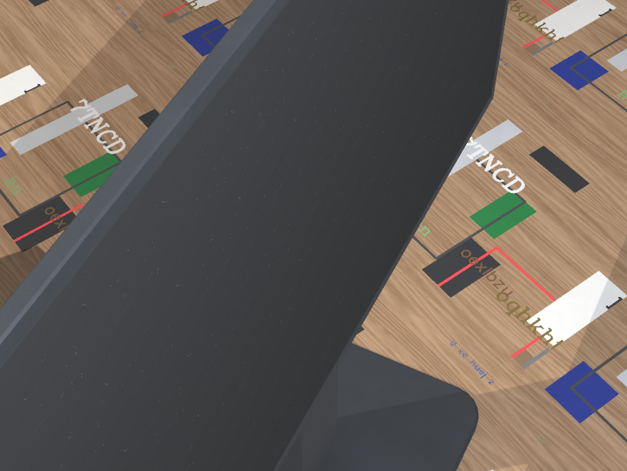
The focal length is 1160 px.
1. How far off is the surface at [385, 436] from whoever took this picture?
874 mm
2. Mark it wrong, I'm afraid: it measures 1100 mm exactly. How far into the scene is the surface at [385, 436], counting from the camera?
1100 mm
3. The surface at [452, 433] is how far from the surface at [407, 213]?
244 mm
